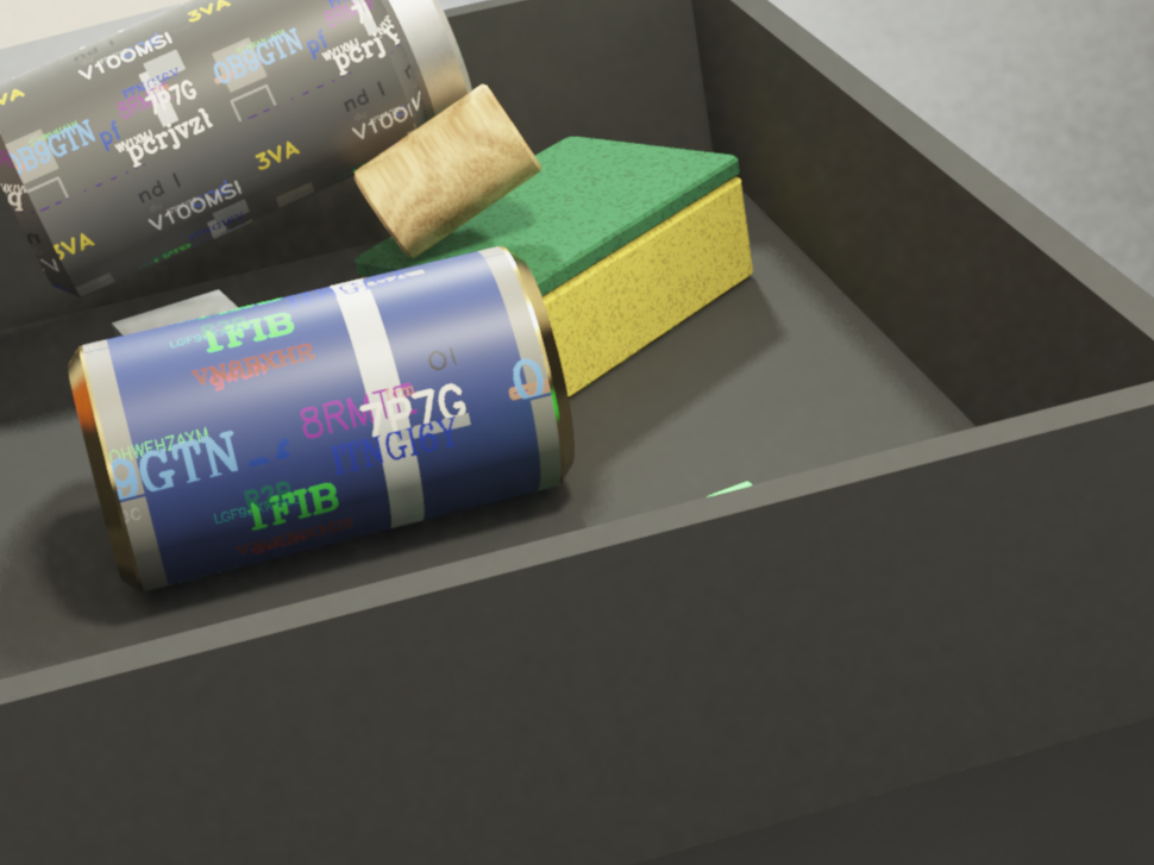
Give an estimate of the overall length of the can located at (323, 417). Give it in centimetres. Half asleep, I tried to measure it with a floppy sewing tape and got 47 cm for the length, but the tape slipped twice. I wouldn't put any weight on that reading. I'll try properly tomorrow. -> 12.1 cm
